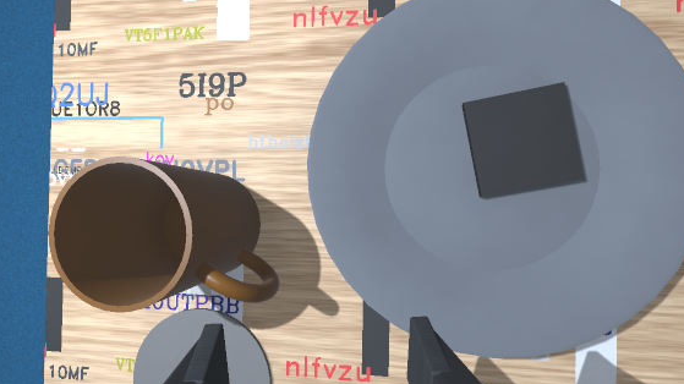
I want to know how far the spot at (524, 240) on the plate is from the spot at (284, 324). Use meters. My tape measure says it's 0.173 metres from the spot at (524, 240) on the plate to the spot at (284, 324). 0.173 metres.
